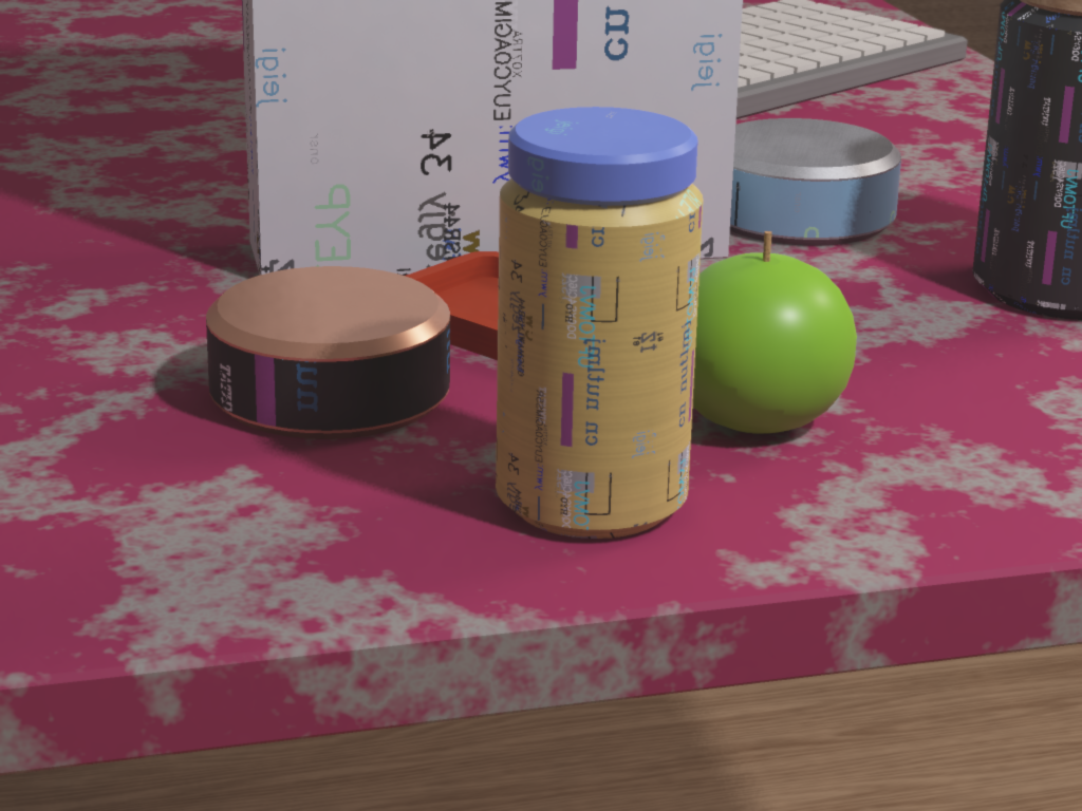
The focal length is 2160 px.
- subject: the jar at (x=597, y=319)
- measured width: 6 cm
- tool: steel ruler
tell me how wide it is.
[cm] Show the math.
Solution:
Physical size ~ 6.0 cm (your figure)
Answer: 6.0 cm
